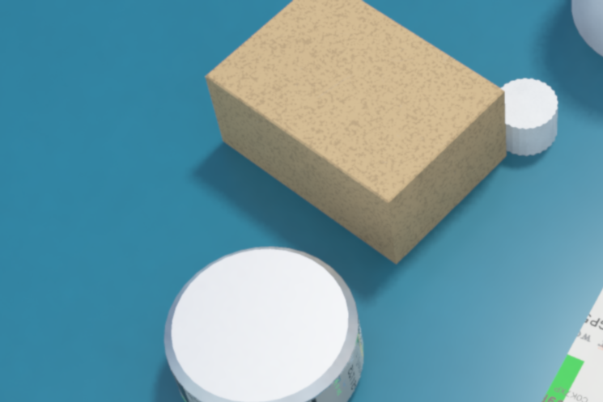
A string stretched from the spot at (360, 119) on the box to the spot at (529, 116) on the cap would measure 86 mm.
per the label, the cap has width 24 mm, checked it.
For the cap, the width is 24 mm.
